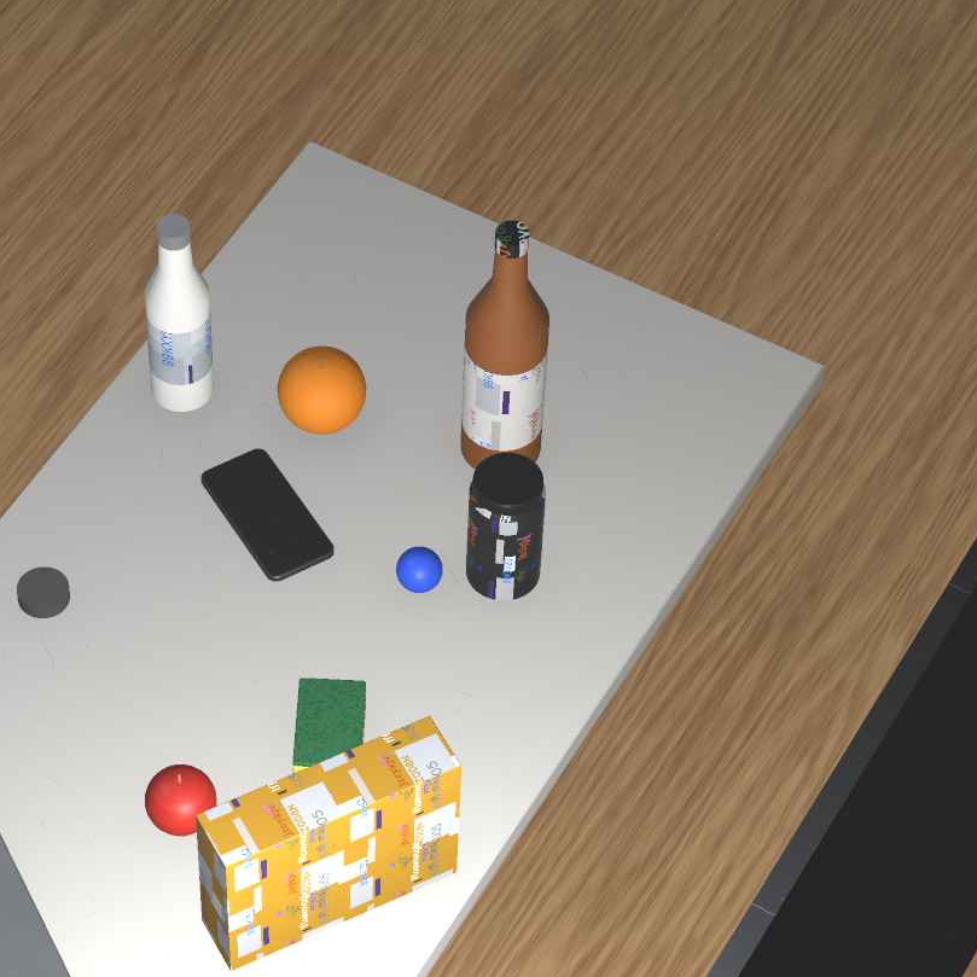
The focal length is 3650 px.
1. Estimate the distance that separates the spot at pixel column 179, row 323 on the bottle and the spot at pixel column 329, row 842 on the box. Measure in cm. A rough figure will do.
59 centimeters
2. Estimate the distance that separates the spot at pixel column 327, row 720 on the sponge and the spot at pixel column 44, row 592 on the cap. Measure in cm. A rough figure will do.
30 centimeters
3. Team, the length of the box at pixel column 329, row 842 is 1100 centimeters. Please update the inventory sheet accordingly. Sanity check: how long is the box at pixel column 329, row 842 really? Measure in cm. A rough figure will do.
About 24 centimeters, going by the photo. Is 1100 centimeters a typo?
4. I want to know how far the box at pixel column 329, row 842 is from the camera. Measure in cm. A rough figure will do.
303 centimeters
